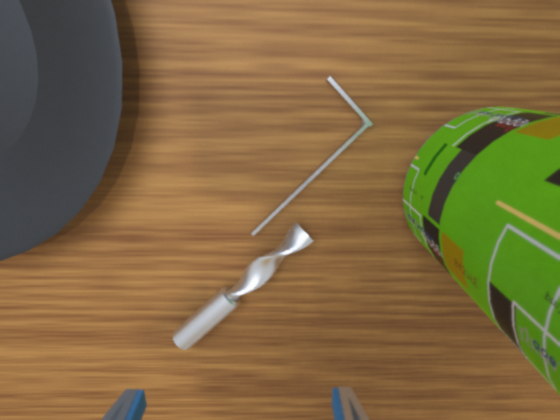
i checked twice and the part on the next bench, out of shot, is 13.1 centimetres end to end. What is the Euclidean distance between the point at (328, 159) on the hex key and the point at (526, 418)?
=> 21.7 centimetres
